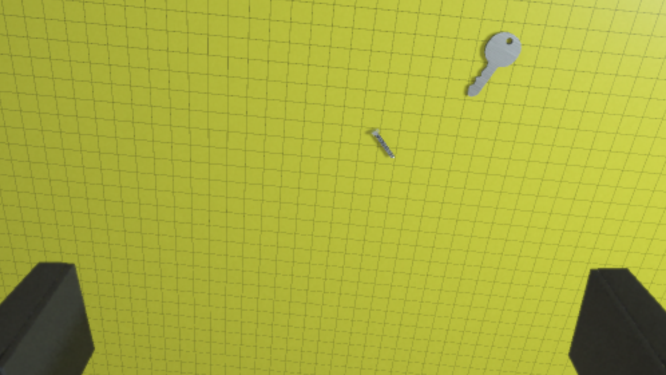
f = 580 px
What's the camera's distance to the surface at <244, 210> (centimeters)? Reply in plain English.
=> About 39.3 centimeters from the camera.
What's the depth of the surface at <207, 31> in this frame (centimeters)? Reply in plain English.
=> It's 33.6 centimeters away.
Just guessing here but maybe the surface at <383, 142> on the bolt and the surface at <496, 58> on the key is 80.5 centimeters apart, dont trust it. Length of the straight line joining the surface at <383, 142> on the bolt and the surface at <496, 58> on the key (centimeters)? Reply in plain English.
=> The distance is about 8.2 centimeters.
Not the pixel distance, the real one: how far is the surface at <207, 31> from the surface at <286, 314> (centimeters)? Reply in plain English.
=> It comes to 21.2 centimeters.
